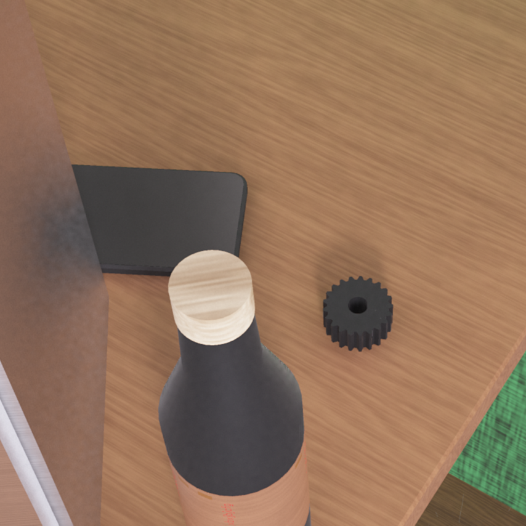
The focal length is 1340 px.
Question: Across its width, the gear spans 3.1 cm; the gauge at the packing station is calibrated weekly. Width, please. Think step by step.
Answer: True span ≈ 3.1 cm (from the question)
There's nothing to calculate: the width is 3.1 cm.
